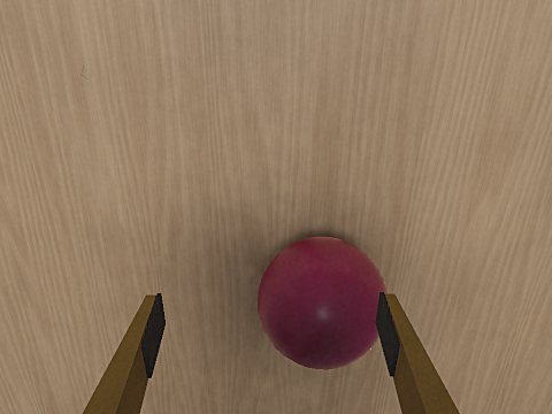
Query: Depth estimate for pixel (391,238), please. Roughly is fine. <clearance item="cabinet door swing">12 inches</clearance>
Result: 11 inches
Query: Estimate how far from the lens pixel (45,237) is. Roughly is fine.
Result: 11 inches
